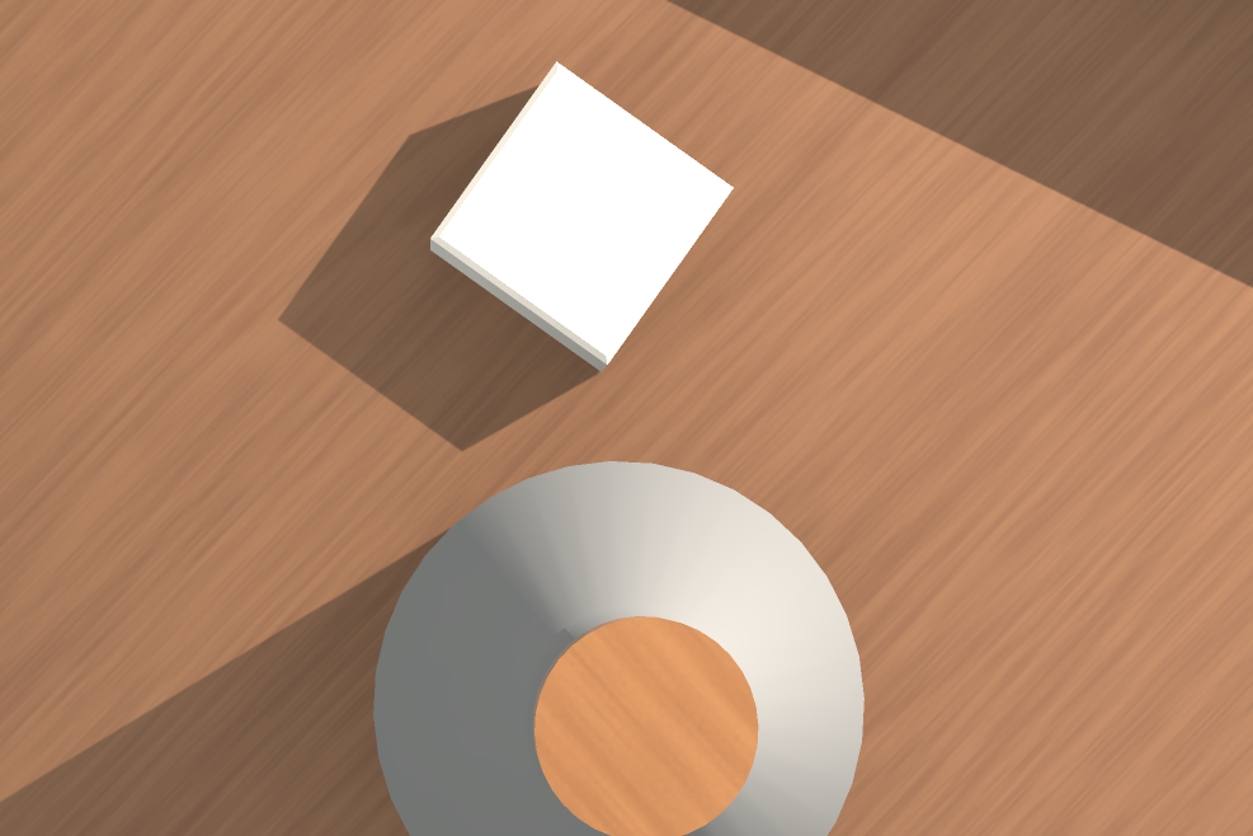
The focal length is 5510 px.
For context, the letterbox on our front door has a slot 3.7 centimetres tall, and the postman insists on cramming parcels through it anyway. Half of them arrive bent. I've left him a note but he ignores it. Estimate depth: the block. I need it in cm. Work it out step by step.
Real size ~ 3.9 cm
Edge pixels: (490, 153), (667, 279)
Size in pixels = sqrt((667 - 490)**2 + (279 - 153)**2) = 217 px
Distance = focal length * real size / size in pixels = 5510 * 3.9 / 217 = 99.0 cm
